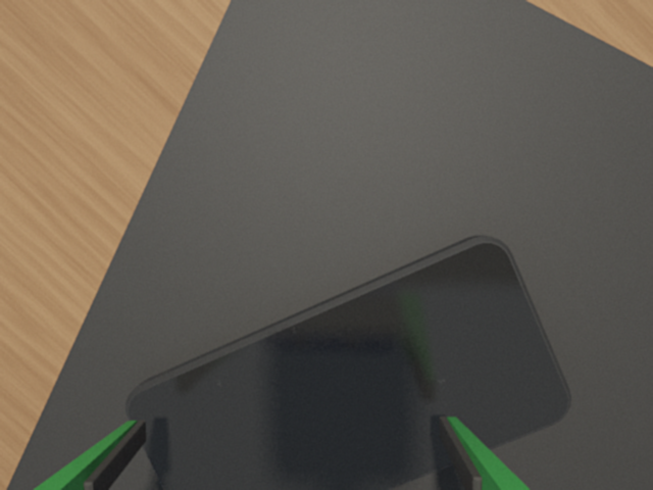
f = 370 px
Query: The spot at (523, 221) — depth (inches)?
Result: 4.9 inches.
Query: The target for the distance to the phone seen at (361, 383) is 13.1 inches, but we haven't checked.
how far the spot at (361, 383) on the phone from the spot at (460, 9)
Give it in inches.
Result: 4.9 inches.
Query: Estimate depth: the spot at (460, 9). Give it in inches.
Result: 4.7 inches.
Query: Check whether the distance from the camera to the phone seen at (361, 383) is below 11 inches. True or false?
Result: True.
